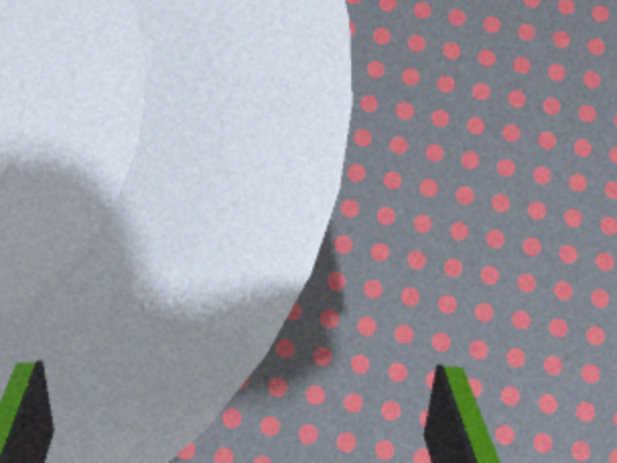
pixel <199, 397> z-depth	0.154 meters.
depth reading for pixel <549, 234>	0.188 meters.
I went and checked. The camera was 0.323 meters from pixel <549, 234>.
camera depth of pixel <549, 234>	0.323 meters.
